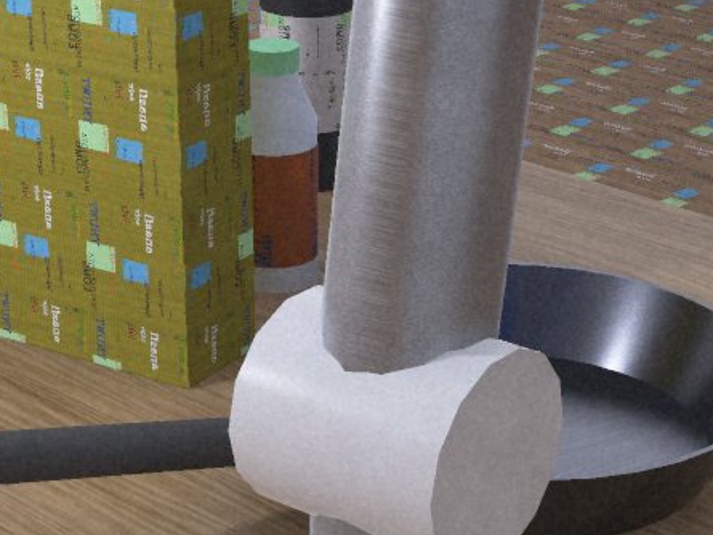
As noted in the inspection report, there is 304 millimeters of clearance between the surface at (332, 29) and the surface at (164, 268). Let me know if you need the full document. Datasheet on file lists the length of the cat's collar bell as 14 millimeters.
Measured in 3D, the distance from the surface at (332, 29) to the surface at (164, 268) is 304 millimeters.
